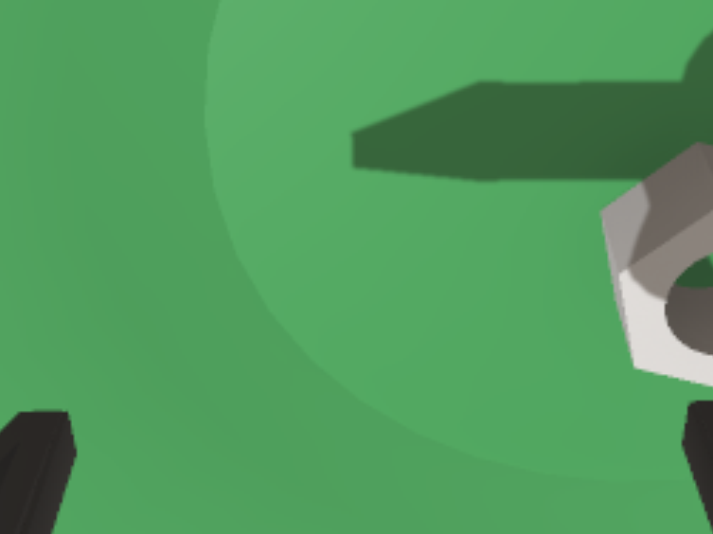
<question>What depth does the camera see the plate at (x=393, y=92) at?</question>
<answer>6.3 inches</answer>
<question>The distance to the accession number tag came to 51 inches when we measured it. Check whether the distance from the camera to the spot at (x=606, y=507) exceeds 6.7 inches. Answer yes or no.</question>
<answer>Yes</answer>
